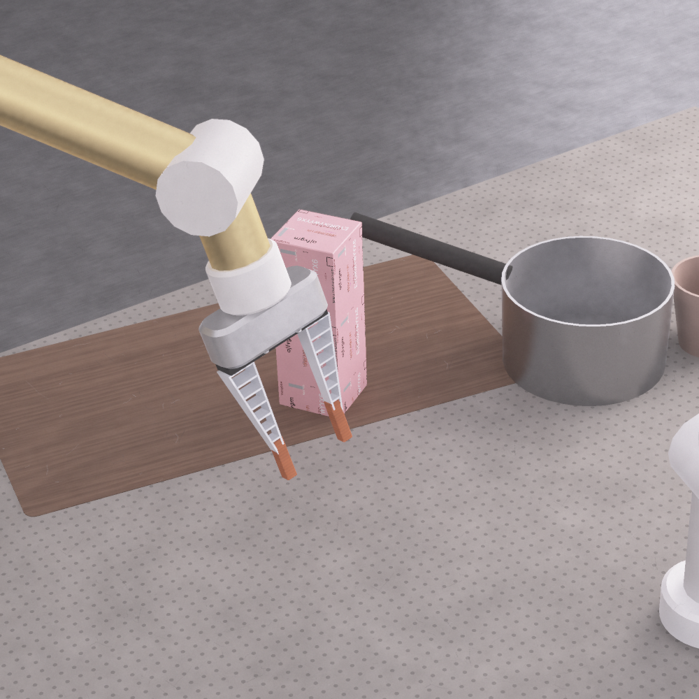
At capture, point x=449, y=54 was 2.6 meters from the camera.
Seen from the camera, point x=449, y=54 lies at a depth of 2.6 meters.
